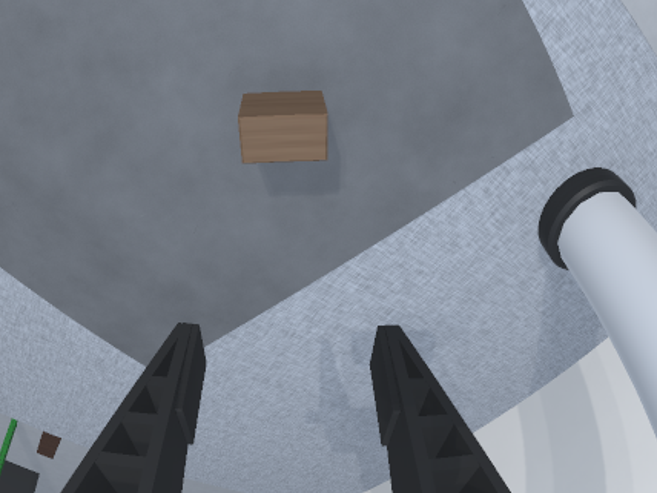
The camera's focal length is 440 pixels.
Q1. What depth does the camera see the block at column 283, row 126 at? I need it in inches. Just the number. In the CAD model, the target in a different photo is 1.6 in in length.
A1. 8.7

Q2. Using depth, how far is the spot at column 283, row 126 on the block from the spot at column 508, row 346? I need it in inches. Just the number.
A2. 13.4

